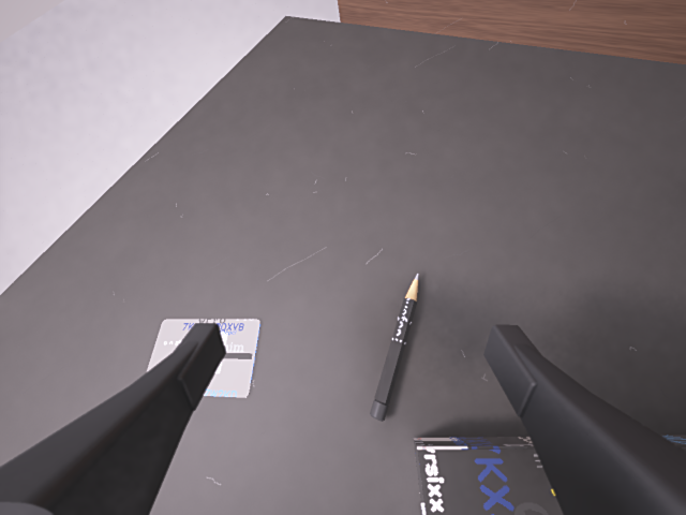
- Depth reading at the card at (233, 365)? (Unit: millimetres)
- Maybe 197 mm.
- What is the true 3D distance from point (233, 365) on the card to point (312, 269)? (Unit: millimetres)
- I'd say 92 mm.
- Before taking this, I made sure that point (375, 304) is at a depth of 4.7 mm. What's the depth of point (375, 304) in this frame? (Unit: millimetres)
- That 4.7 mm doesn't fit this picture. I'd estimate 200 mm.
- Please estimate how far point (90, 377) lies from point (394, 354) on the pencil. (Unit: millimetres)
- Looks like 237 mm.
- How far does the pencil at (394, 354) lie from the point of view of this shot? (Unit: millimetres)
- Around 175 mm.
